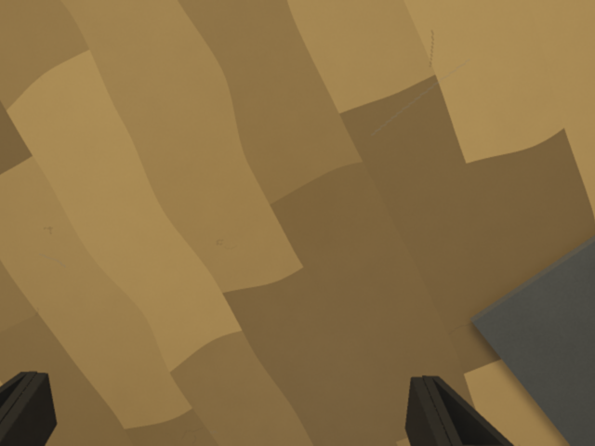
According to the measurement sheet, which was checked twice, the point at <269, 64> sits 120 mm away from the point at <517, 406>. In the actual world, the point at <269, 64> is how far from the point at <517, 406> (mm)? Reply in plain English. That's given as 120 mm.
